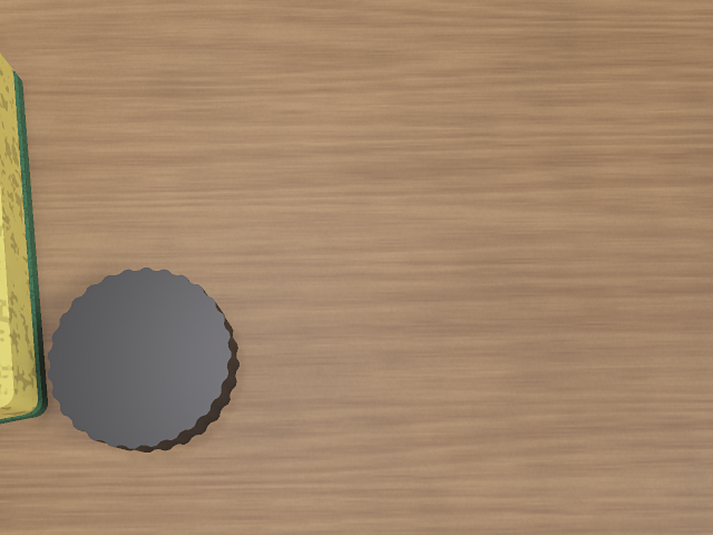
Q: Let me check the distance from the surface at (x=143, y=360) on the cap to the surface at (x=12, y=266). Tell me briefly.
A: Looks like 4.2 centimeters.
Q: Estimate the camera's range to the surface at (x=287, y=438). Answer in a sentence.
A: The surface at (x=287, y=438) sits about 20.8 centimeters away.
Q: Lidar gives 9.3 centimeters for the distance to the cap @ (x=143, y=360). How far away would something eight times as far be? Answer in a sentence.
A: Going by the figure you gave, it's 74.4 centimeters.
